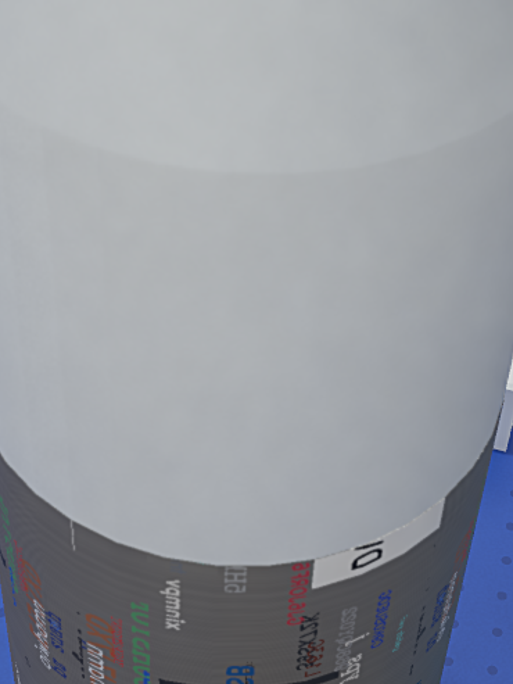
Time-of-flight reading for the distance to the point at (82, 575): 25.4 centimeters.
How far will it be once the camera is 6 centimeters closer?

19.4 centimeters.

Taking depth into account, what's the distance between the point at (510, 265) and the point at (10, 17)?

7.5 centimeters.

